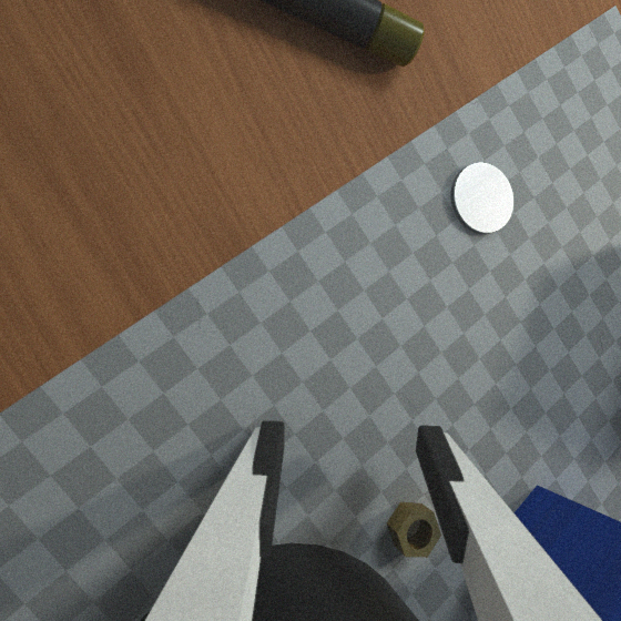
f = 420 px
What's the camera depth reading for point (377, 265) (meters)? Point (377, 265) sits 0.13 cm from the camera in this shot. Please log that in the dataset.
That 0.13 cm doesn't fit this picture. I'd estimate 0.128m.

